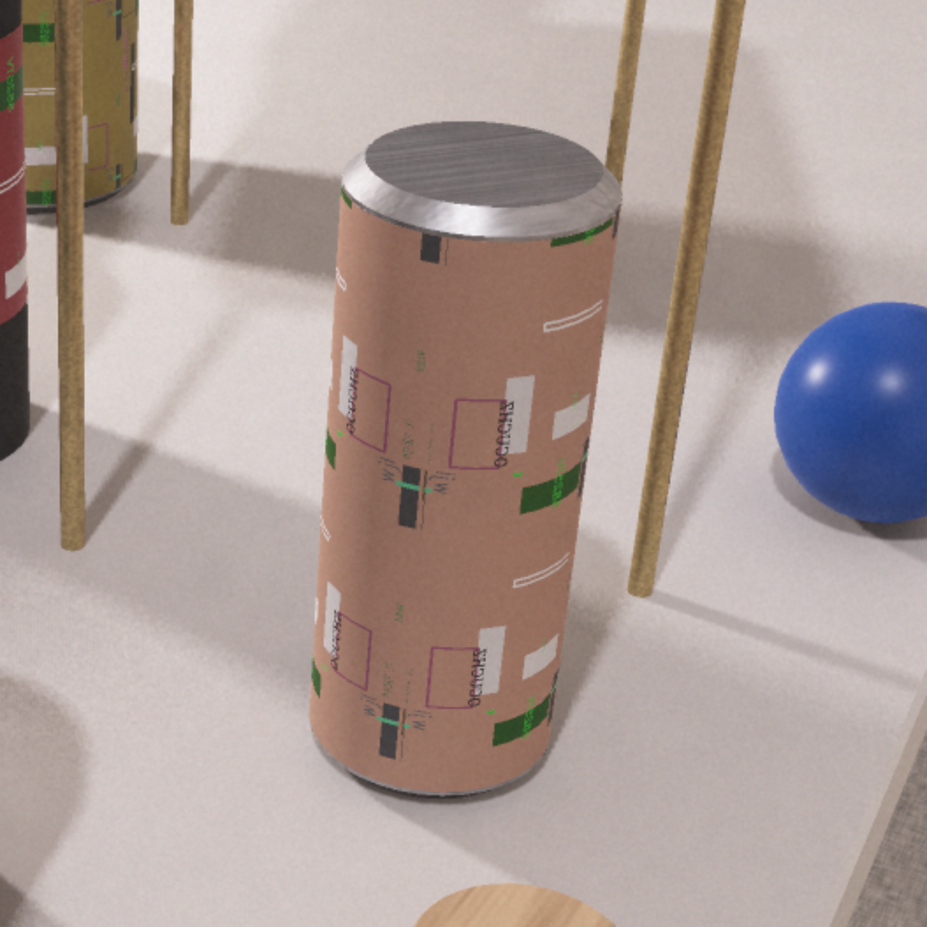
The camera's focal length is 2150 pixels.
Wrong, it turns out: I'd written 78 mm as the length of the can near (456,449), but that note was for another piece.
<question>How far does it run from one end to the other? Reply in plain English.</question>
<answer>My estimate is 139 mm.</answer>
